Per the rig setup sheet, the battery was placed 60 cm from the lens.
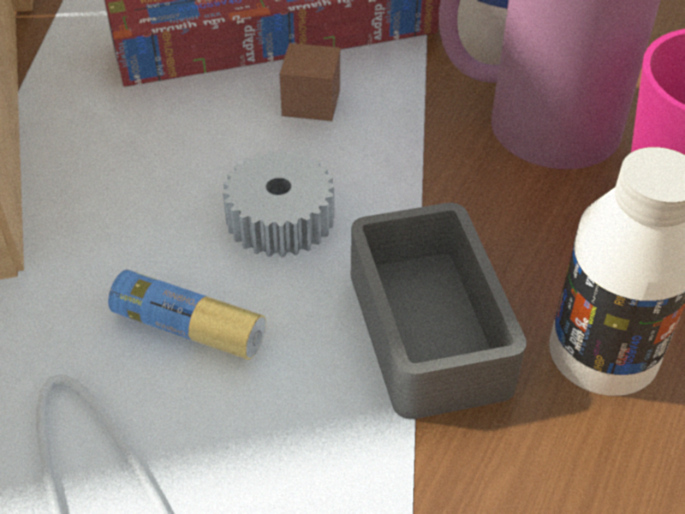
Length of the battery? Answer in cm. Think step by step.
Distance from the camera ≈ 60.0 cm (given)
Opposite edges: (110, 288), (262, 339)
Size in the image = sqrt((262 - 110)^2 + (339 - 288)^2) = 160 px
Focal length ≈ 970 px
True size = distance from the camera * size in the image / focal length = 60.0 * 160 / 970 = 9.9 cm
